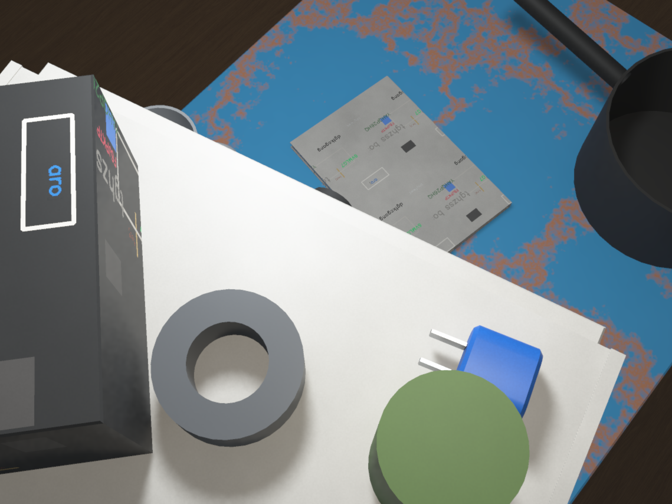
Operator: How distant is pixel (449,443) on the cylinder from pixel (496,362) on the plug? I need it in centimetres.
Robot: about 5.9 cm
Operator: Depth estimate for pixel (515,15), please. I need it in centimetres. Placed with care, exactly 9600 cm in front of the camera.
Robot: It looks closer to 93.1 cm, so I'd double-check that 9600 cm.
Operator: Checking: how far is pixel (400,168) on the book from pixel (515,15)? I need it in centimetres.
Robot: about 26.2 cm
